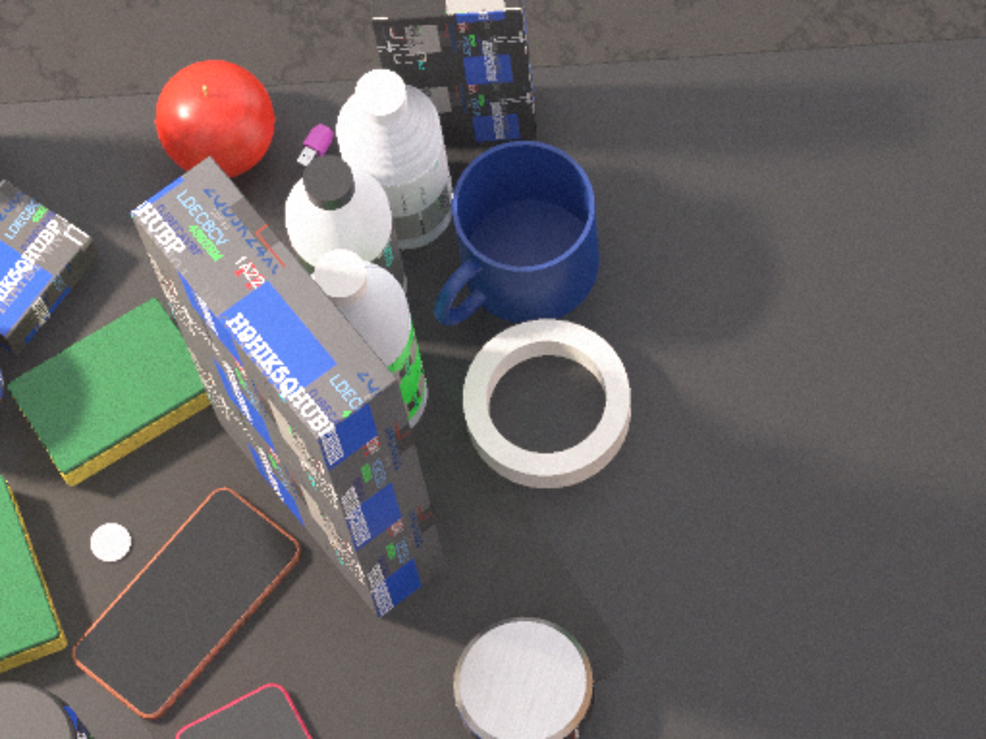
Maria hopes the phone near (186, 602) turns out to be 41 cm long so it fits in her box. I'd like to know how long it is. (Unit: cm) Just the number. 15
